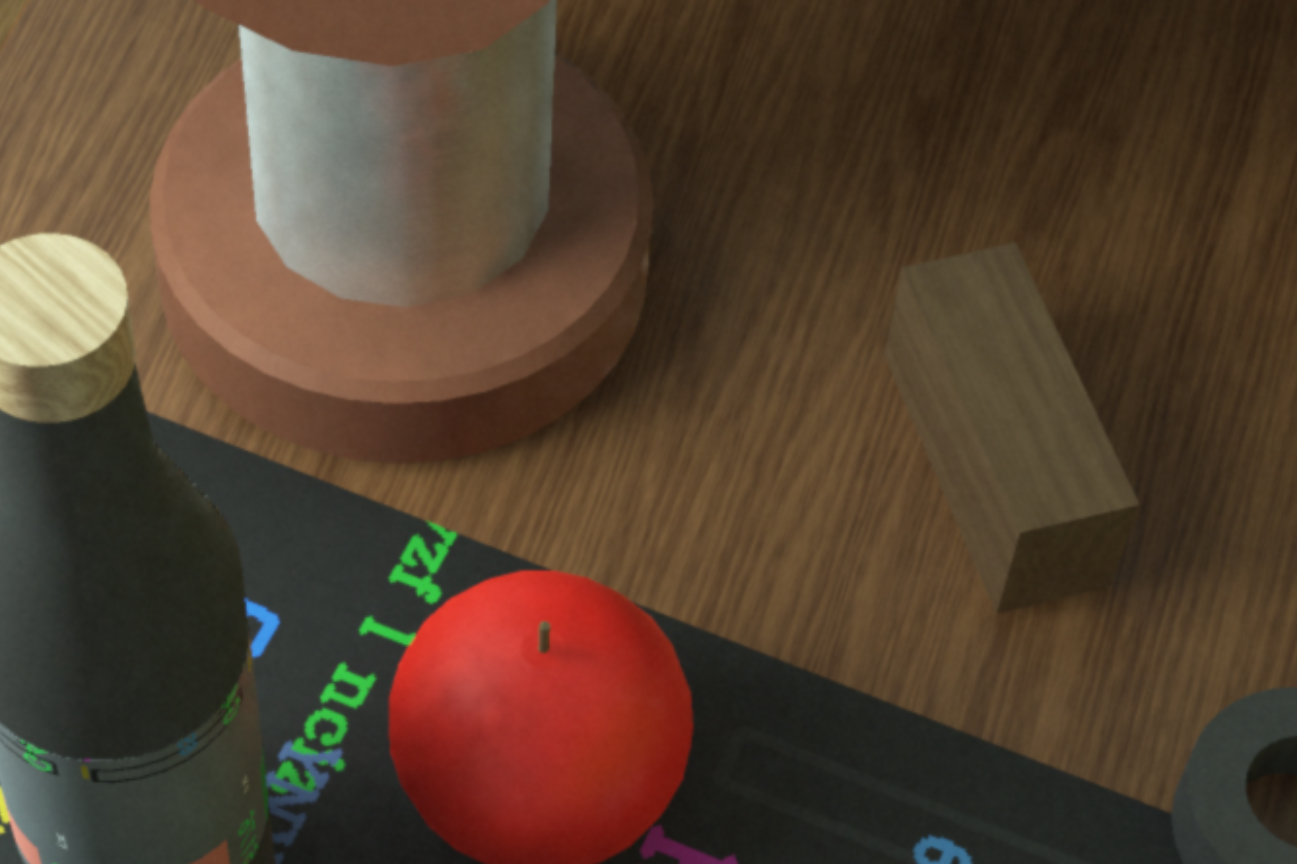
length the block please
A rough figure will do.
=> around 10 cm
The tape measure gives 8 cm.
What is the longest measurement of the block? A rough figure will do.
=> 8 cm
